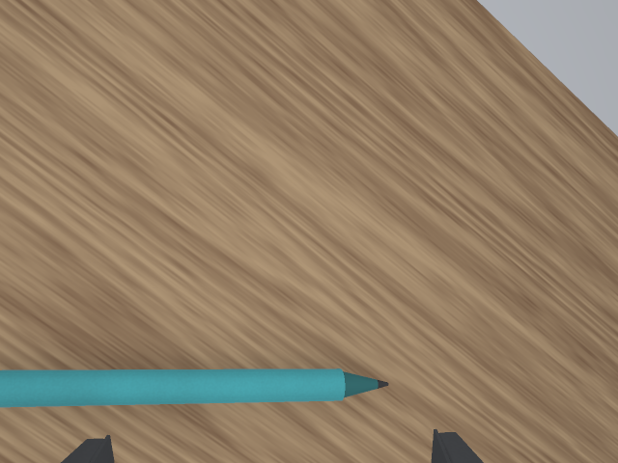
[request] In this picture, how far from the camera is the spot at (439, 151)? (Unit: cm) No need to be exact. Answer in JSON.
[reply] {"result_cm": 17}
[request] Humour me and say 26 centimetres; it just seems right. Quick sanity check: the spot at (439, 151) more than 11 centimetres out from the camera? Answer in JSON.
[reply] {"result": true}
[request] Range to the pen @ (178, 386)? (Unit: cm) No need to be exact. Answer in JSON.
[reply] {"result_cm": 13}
